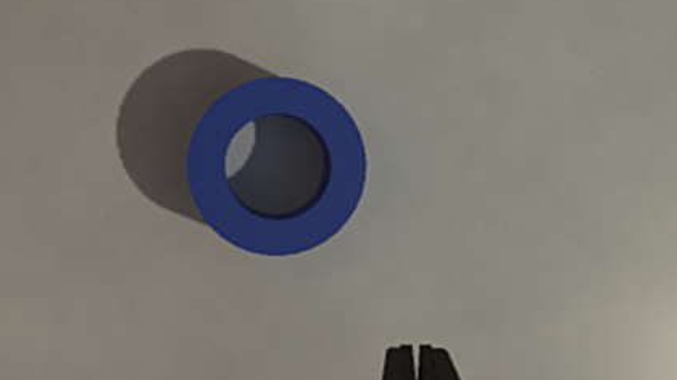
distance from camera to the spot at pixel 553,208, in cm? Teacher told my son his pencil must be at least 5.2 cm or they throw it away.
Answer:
The camera is 23.2 cm from the spot at pixel 553,208.
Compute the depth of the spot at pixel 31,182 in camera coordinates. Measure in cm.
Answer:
About 20.8 cm from the camera.
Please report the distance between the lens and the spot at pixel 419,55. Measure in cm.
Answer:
The depth is 22.2 cm.
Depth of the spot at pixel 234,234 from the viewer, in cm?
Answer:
19.9 cm, roughly.
